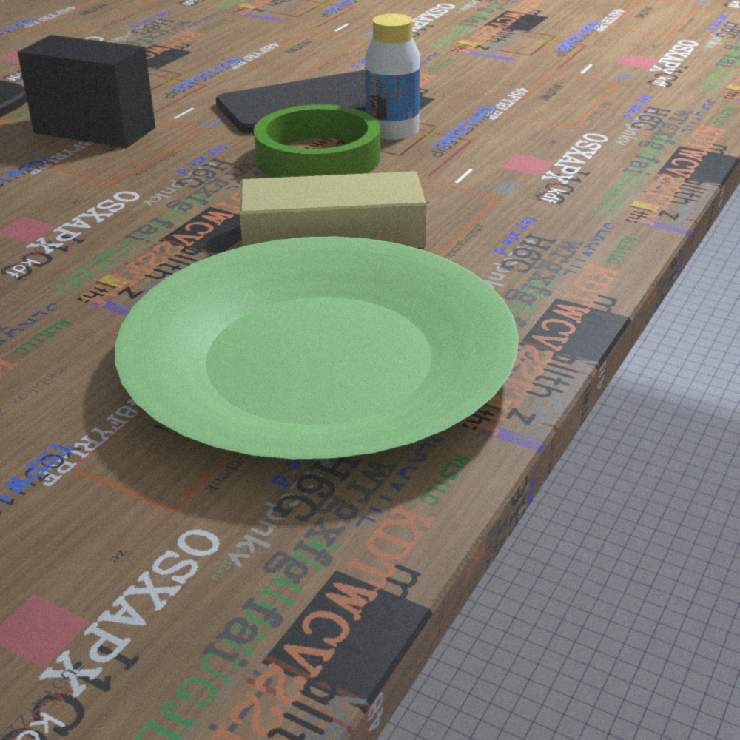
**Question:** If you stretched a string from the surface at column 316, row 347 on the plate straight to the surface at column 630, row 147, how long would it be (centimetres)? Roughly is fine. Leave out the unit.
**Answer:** 36

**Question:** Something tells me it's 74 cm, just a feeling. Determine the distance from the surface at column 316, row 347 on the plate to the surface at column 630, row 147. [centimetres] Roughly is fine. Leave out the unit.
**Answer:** 36

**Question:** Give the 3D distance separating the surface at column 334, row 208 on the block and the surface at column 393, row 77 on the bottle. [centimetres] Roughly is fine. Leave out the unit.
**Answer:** 19

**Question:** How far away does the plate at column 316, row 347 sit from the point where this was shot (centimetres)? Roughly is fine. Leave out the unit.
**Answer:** 59

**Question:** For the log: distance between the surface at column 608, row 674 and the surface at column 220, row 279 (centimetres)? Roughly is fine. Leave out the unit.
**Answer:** 99

